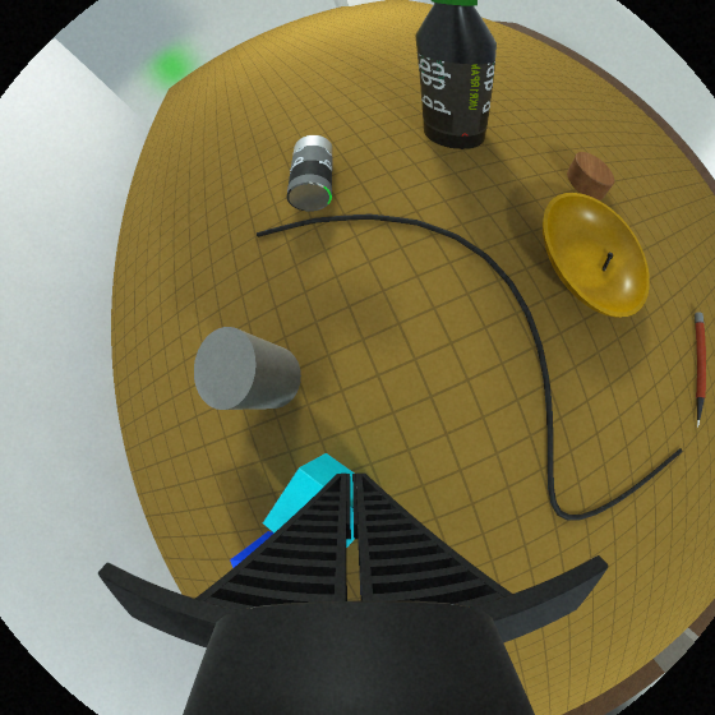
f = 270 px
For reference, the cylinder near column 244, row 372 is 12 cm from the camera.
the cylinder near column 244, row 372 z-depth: 12 cm.
